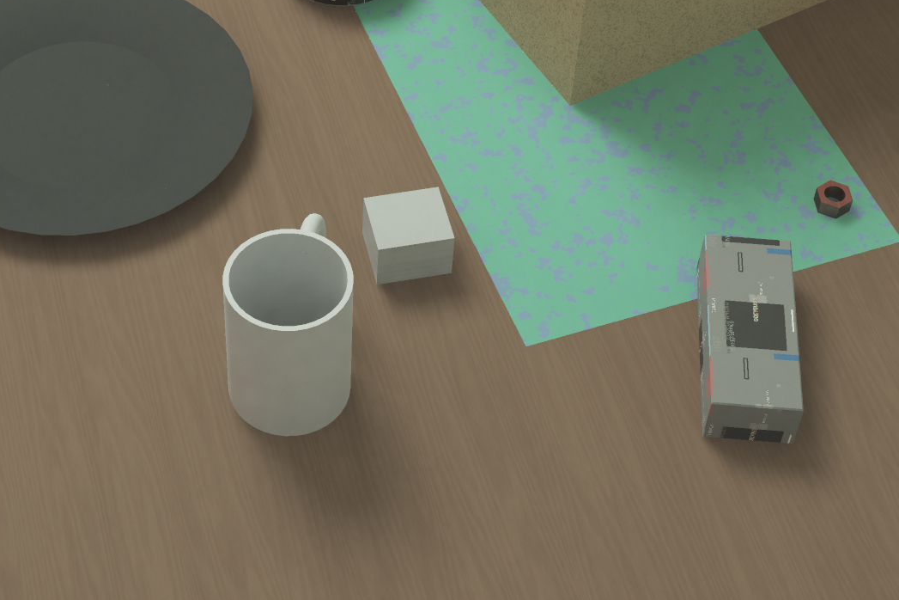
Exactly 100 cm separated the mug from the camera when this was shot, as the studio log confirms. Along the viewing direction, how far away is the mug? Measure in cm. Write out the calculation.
Distance ~ 100.0 cm (from the question)
No estimate is needed, so the answer is 100.0 cm.
